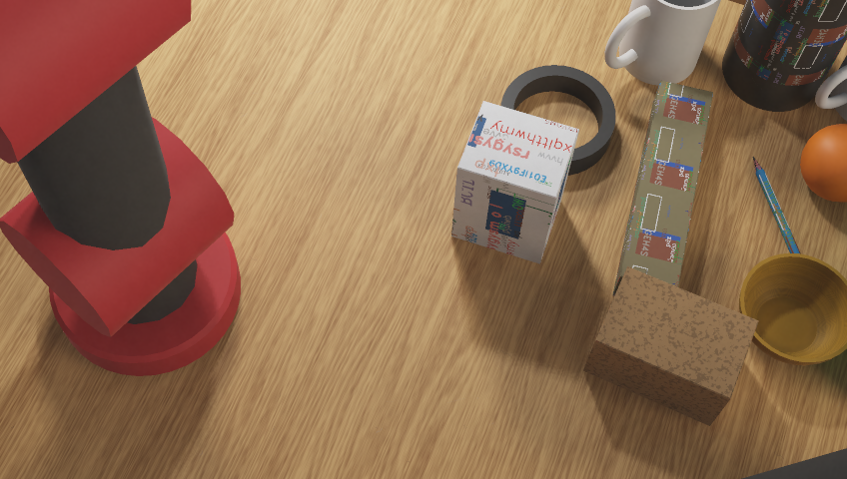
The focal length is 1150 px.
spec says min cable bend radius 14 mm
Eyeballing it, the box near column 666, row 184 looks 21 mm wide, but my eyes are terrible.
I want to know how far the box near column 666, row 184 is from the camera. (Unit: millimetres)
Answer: Looks like 930 mm.
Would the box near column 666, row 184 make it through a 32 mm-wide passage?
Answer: no
